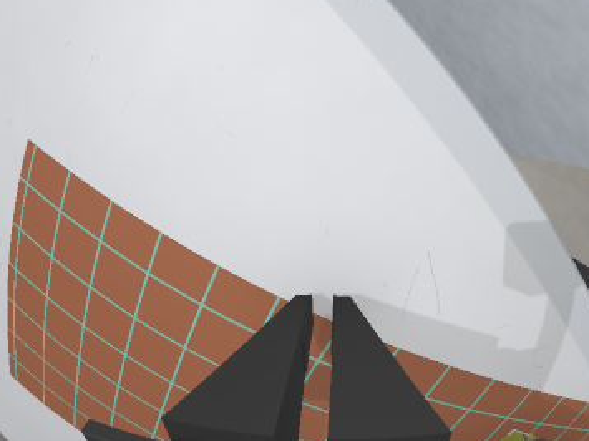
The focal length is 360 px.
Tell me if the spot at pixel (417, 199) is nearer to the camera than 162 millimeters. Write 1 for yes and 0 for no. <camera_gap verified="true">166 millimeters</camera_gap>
0
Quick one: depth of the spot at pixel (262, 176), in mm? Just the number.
173
